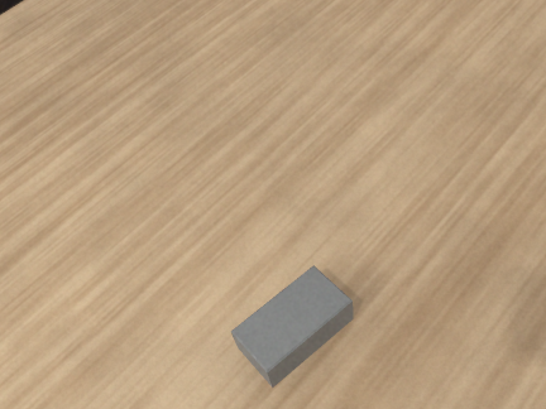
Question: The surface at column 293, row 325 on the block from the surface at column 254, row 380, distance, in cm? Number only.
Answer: 3.4

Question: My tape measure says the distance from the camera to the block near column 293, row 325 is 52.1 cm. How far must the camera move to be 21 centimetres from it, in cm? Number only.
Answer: 31.1

